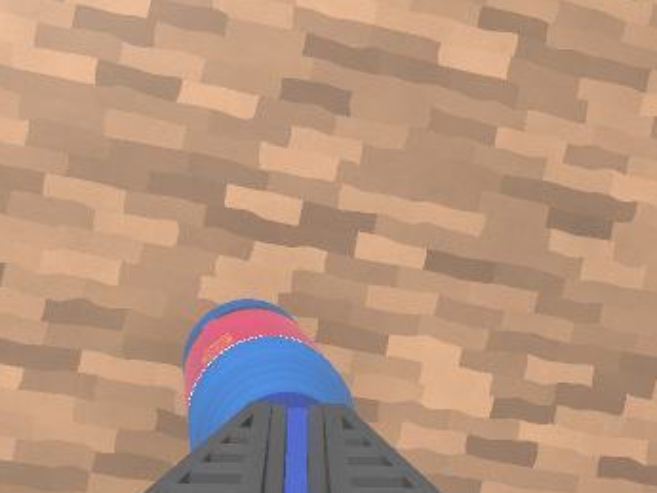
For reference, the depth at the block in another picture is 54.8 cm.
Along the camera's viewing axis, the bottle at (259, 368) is 20.4 cm out.
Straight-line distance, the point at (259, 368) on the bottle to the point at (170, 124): 10.6 cm.
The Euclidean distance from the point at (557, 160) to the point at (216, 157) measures 12.6 cm.
